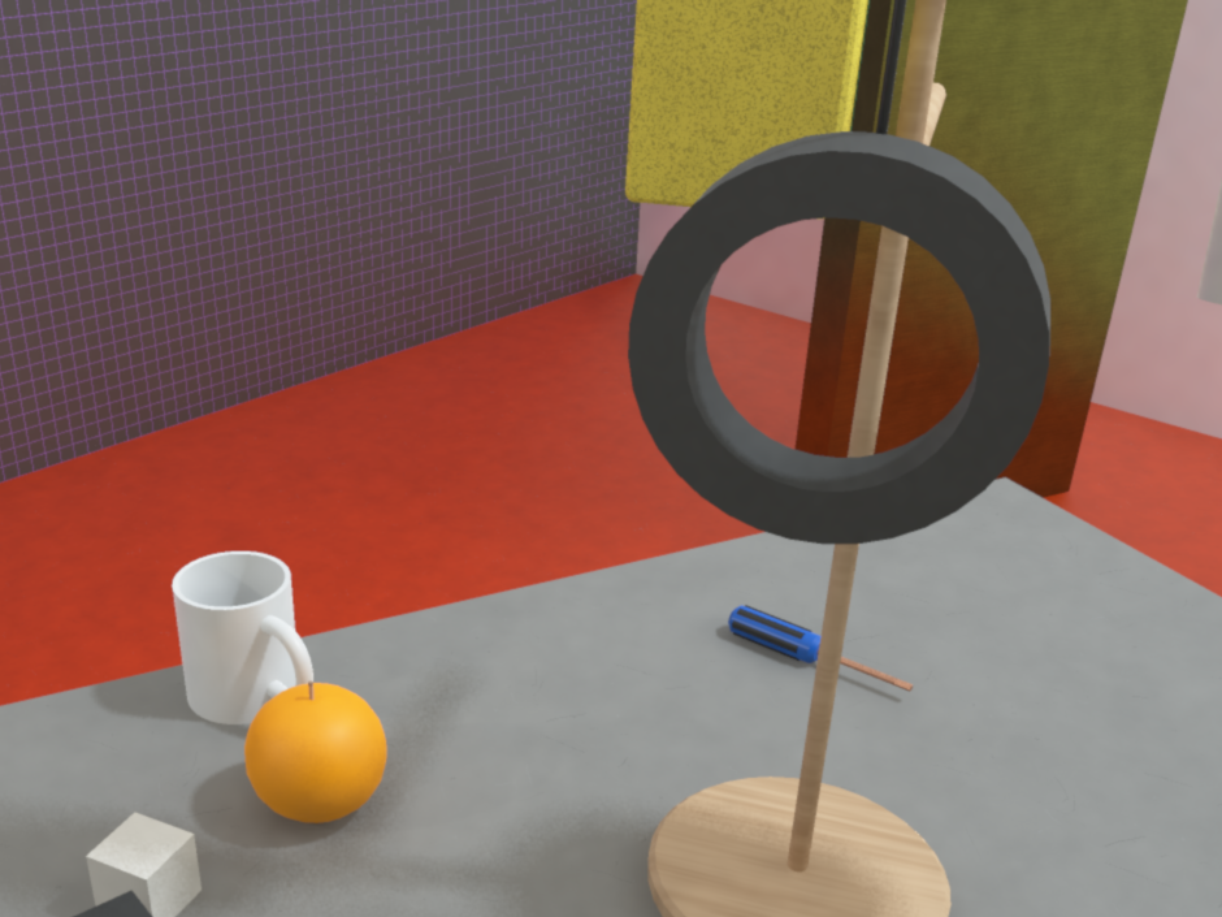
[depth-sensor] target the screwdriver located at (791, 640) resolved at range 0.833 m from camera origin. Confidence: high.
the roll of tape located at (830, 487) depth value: 0.38 m
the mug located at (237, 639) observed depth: 0.758 m
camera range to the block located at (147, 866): 0.63 m
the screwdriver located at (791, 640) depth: 0.833 m
